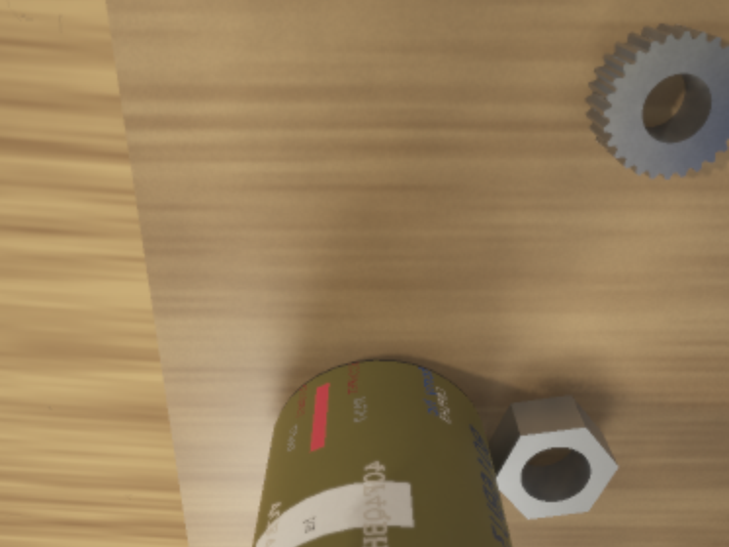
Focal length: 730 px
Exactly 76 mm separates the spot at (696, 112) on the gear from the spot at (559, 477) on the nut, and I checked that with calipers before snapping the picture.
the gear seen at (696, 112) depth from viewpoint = 118 mm
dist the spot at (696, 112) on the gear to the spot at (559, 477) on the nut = 76 mm
